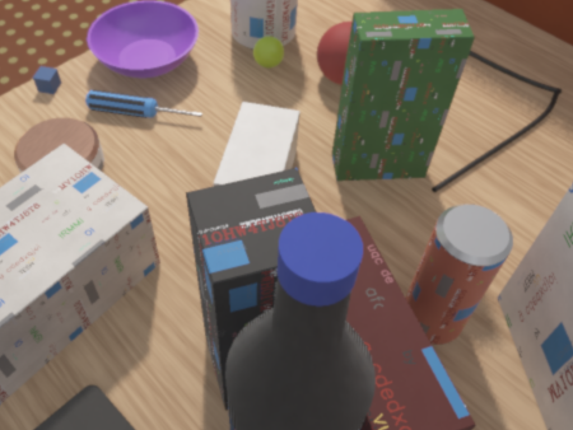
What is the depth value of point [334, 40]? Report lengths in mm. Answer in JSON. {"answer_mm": 674}
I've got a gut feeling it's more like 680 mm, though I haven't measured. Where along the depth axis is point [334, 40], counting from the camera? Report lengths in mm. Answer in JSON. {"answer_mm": 674}
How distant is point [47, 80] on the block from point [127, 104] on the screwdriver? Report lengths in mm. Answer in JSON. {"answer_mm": 103}
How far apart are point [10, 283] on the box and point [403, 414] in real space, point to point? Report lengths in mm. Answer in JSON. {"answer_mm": 294}
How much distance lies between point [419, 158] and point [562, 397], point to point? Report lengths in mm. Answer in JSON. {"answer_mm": 253}
